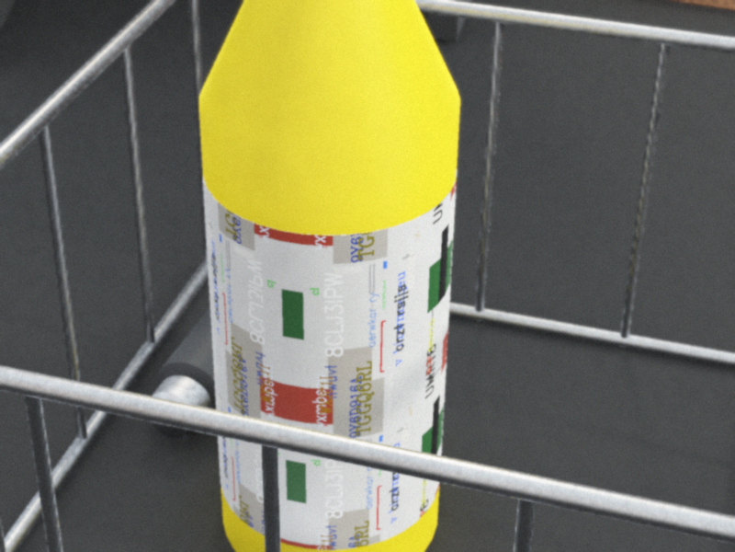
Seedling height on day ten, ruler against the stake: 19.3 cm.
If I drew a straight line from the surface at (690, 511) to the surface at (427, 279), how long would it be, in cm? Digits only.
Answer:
11.2
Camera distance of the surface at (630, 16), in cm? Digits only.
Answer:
71.1
